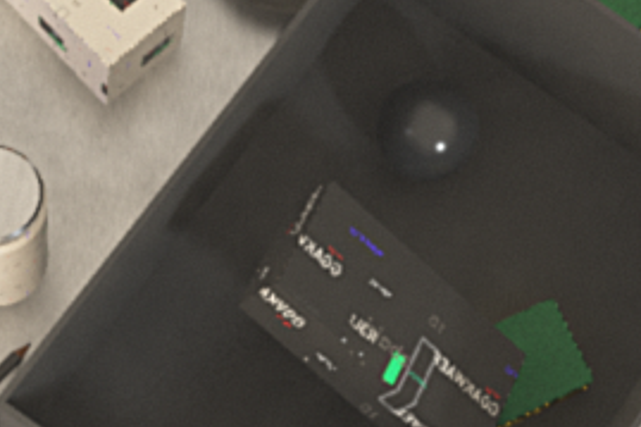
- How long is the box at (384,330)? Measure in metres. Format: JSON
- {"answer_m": 0.17}
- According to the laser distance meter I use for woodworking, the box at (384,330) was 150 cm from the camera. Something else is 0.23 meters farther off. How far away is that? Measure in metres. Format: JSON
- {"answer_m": 1.73}
